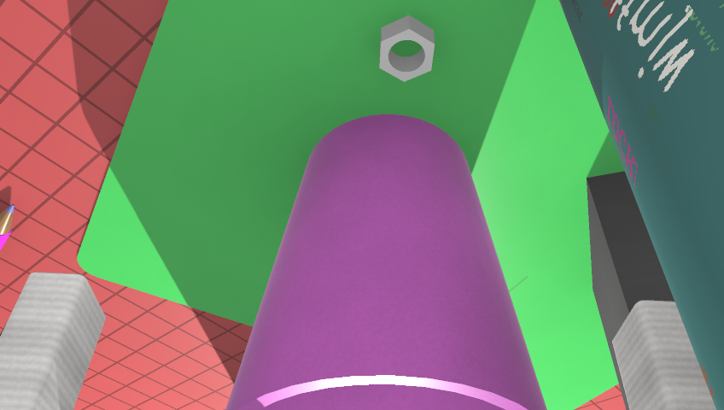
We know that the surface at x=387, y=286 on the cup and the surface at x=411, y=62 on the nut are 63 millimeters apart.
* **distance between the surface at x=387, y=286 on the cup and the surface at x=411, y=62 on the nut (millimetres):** 63
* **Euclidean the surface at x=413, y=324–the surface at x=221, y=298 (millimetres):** 137
